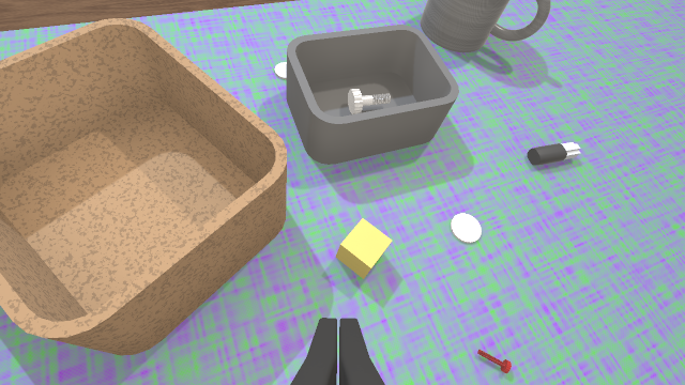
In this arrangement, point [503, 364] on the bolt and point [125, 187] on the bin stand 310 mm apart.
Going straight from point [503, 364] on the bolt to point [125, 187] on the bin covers 310 mm.
